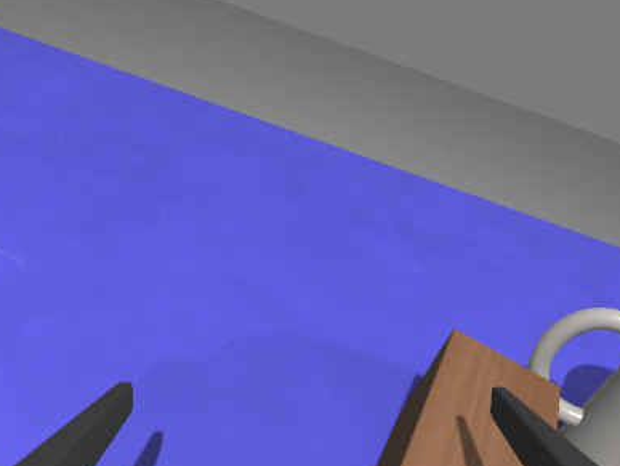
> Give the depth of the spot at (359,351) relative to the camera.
Roughly 29.2cm
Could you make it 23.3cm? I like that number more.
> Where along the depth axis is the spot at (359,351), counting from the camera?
Roughly 29.2cm
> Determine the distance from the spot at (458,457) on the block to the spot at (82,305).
Roughly 19cm
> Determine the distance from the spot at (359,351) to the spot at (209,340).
Roughly 8.4cm
